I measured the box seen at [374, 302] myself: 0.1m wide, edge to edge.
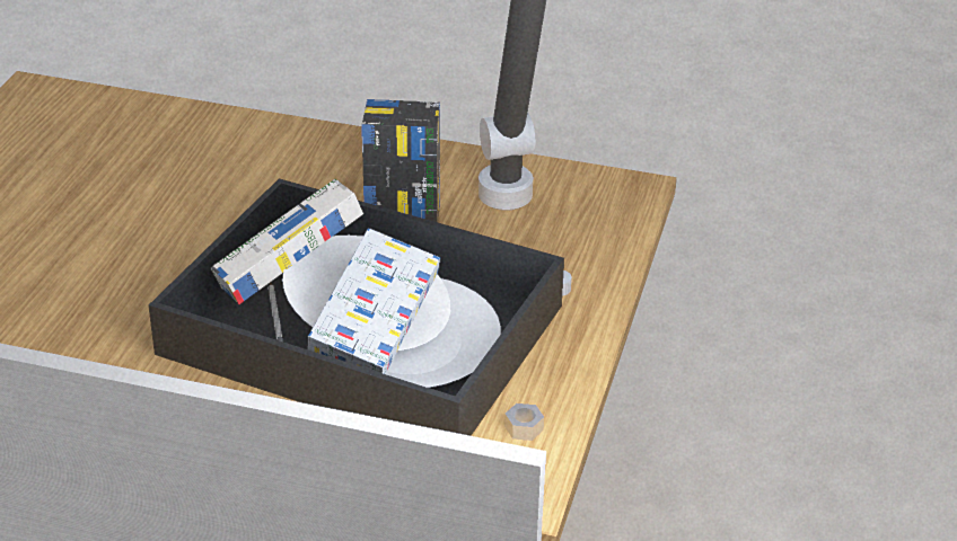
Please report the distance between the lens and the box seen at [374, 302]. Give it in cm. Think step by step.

Real size ~ 10.0 cm (your figure)
Edges: (336, 284), (411, 323)
Size in pixels = sqrt((411 - 336)**2 + (323 - 284)**2) = 85 px
Focal length ~ 1680 px
Depth = focal length * real size / size in pixels = 1680 * 10.0 / 85 = 197.6 cm
